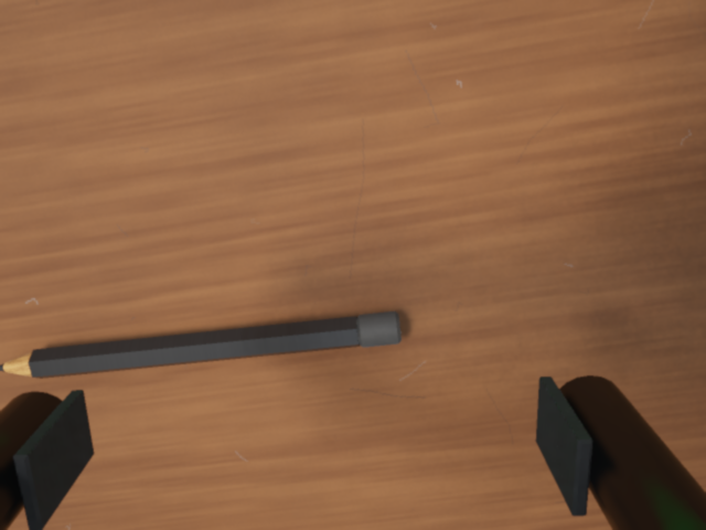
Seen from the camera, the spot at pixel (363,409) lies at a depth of 8 inches.
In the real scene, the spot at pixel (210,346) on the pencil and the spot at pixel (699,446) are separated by 7 inches, point to point.
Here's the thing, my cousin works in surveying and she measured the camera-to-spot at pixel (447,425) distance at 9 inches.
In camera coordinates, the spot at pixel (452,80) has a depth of 8 inches.
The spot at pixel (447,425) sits 9 inches from the camera.
